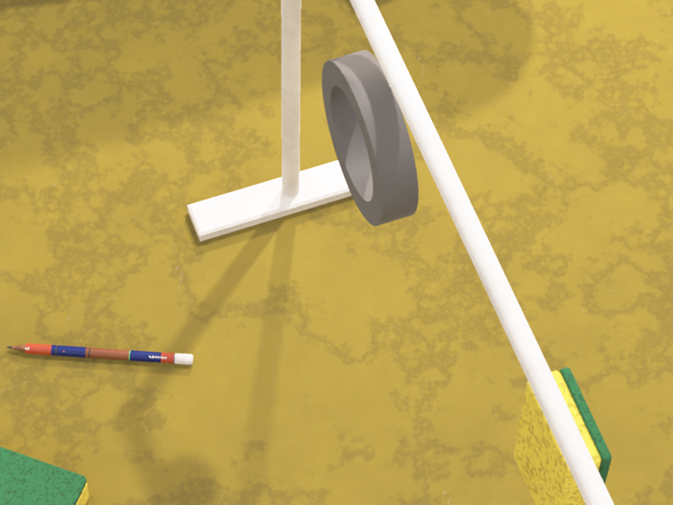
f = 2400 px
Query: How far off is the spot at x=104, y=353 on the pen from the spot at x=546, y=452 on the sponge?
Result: Taking depth into account, the spot at x=546, y=452 on the sponge and the spot at x=104, y=353 on the pen are 0.53 metres apart.
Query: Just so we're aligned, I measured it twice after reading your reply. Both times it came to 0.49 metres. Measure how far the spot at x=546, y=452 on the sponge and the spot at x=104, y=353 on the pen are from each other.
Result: The direct distance between the spot at x=546, y=452 on the sponge and the spot at x=104, y=353 on the pen works out to 0.49 metres.
